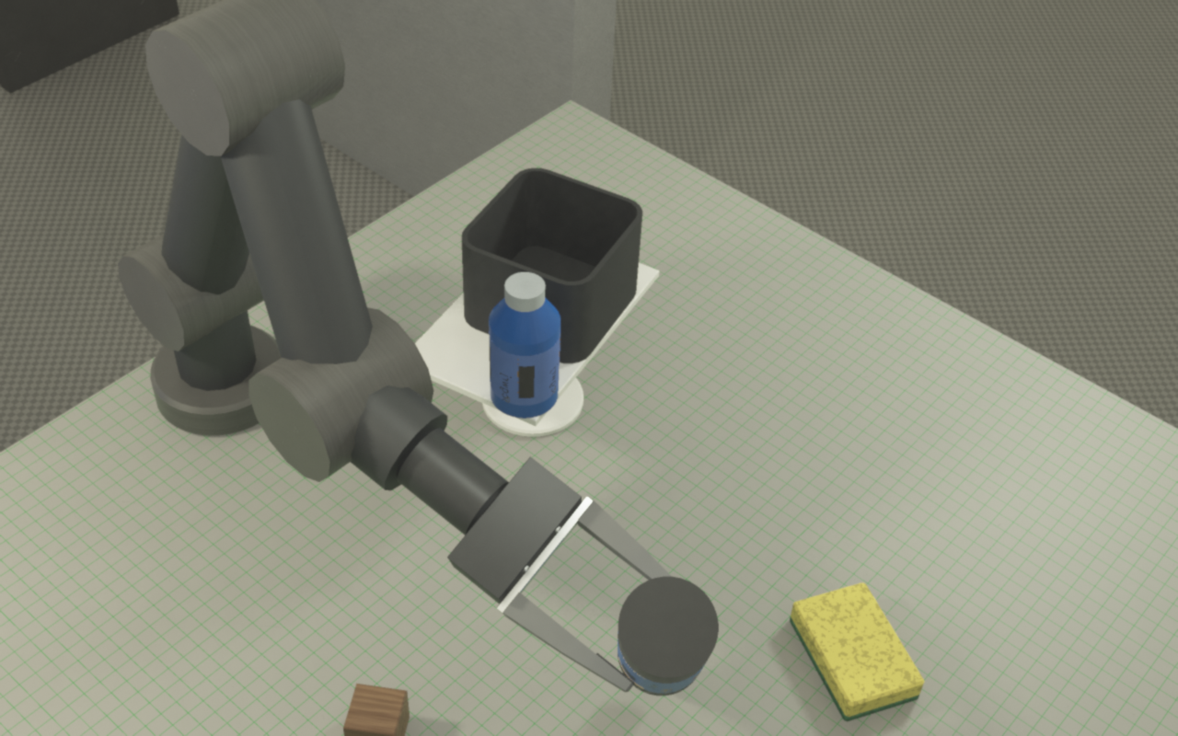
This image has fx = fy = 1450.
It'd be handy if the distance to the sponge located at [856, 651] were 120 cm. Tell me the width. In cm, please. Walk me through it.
Depth ≈ 110.4 cm
Edges: (818, 671), (893, 630)
Span in pixels = √((893 - 818)² + (671 - 630)²) = 85 px
Physical span = depth × span in pixels / focal length = 110.4 × 85 / 1450 = 6.5 cm
